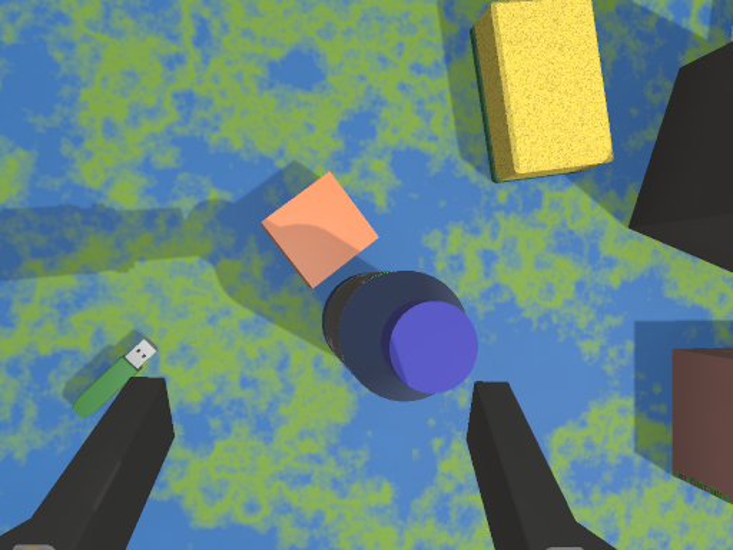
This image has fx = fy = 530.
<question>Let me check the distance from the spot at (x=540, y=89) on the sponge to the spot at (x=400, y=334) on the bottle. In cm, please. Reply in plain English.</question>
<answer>Between the spot at (x=540, y=89) on the sponge and the spot at (x=400, y=334) on the bottle, the distance is 17 centimeters.</answer>
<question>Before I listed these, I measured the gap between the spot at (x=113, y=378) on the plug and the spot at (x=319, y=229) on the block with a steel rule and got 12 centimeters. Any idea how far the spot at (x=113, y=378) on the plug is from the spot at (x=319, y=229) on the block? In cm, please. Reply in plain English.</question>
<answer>Taking depth into account, the spot at (x=113, y=378) on the plug and the spot at (x=319, y=229) on the block are 12 centimeters apart.</answer>
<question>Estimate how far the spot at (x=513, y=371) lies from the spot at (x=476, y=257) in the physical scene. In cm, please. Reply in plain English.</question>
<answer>The Euclidean distance from the spot at (x=476, y=257) to the spot at (x=513, y=371) measures 7 centimeters.</answer>
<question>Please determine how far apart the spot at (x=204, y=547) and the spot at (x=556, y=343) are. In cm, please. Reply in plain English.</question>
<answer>The Euclidean distance from the spot at (x=204, y=547) to the spot at (x=556, y=343) measures 22 centimeters.</answer>
